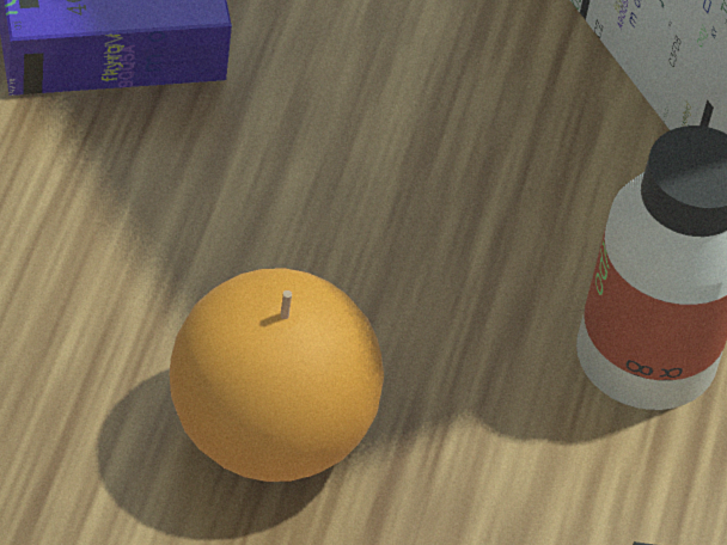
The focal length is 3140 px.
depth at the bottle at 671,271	88.9cm
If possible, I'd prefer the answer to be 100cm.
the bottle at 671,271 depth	88.9cm
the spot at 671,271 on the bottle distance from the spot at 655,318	2cm
